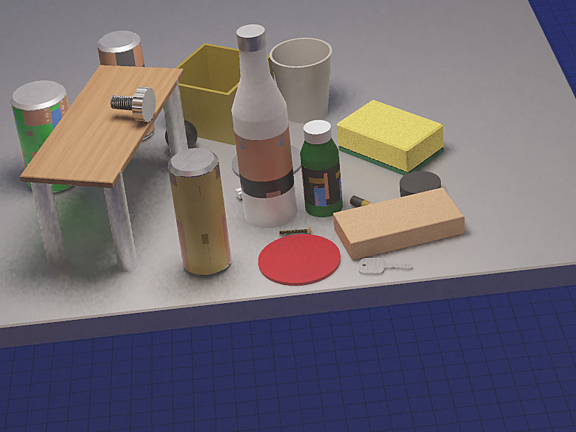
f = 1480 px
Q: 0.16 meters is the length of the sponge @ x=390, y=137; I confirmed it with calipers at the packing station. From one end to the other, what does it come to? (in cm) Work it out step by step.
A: Actual span = 16.0 cm, as given
There's nothing to calculate: the length is 16.0 cm.
